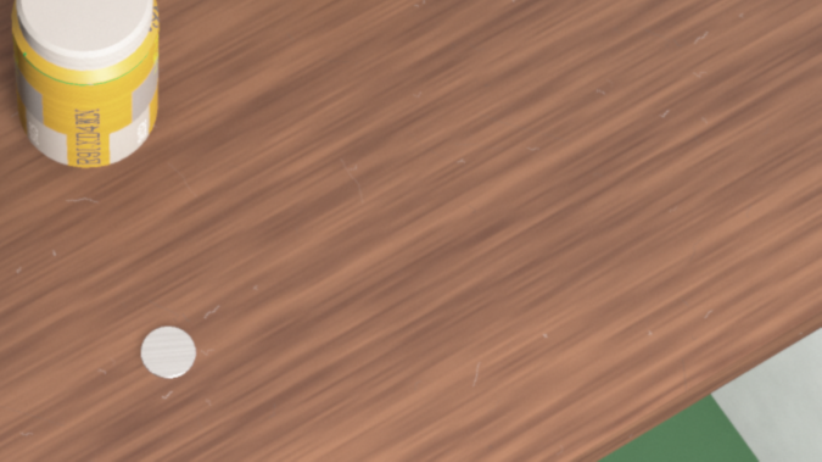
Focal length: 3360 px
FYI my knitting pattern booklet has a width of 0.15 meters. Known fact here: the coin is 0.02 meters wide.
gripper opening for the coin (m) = 0.02
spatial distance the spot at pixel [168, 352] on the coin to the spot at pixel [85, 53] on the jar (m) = 0.12
